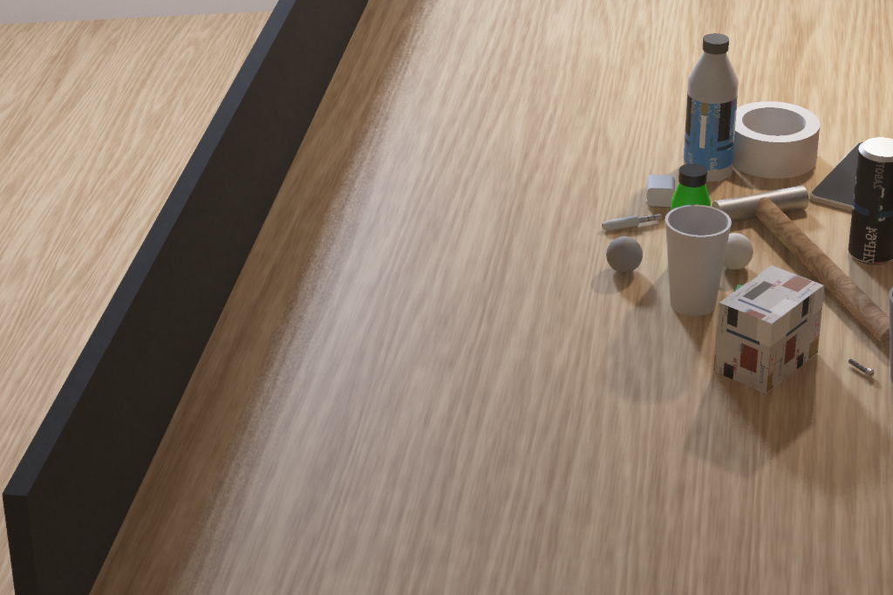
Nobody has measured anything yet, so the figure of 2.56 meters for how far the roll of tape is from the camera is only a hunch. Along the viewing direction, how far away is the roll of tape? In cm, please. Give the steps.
Real size ~ 9.7 cm
Endpoints: (734, 137), (817, 143)
Size in the image = sqrt((817 - 734)**2 + (143 - 137)**2) = 83 px
Focal length ~ 2160 px
Depth = focal length * real size / size in the image = 2160 * 9.7 / 83 = 252.4 cm
